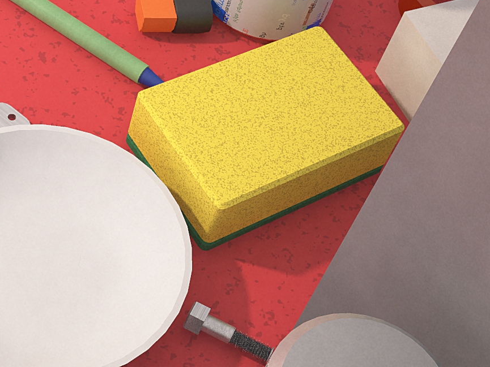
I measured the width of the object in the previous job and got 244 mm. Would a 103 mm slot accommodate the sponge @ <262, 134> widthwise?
yes
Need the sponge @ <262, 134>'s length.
113 mm
